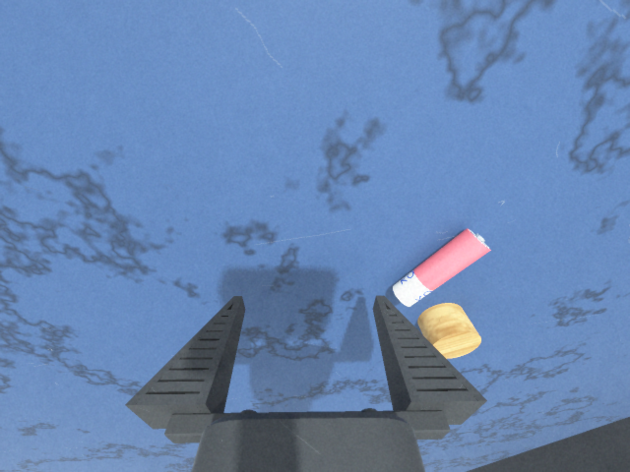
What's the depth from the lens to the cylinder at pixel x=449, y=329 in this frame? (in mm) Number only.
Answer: 145
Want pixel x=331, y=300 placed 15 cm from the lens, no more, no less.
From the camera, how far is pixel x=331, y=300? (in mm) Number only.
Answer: 151
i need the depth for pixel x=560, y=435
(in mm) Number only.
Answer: 361
